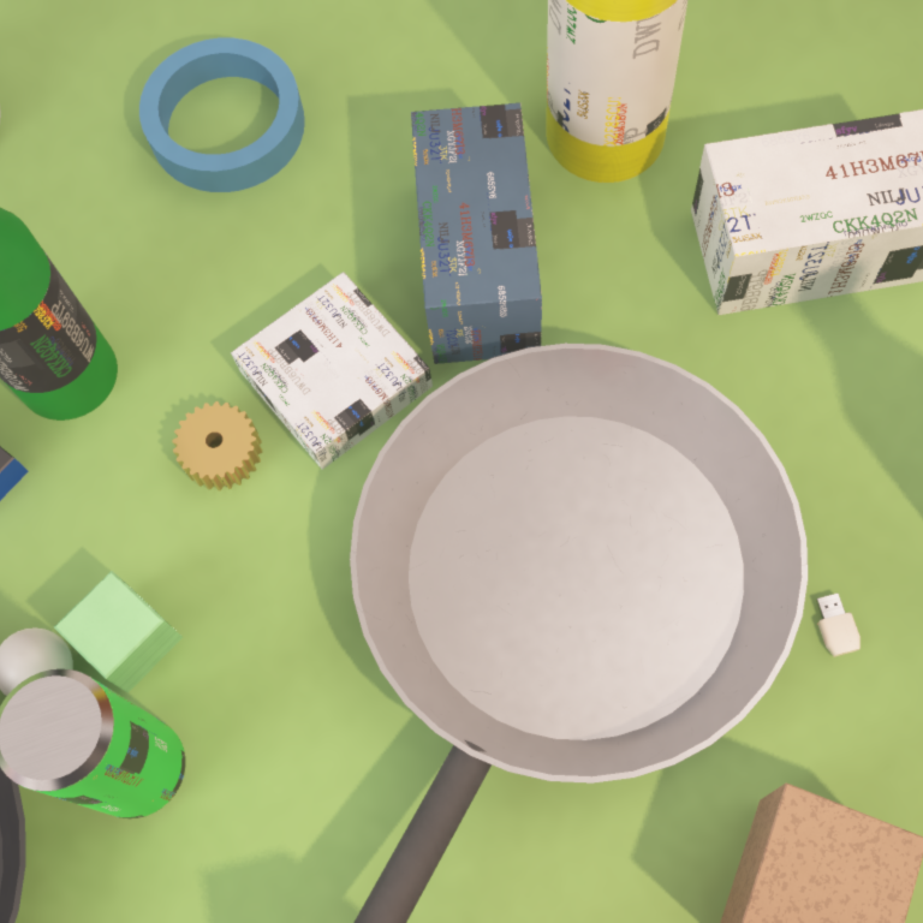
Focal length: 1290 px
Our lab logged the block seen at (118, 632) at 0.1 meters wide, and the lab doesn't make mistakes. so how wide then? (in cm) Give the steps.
Actual size = 10.0 cm (from the question)
So the width is 10.0 cm.
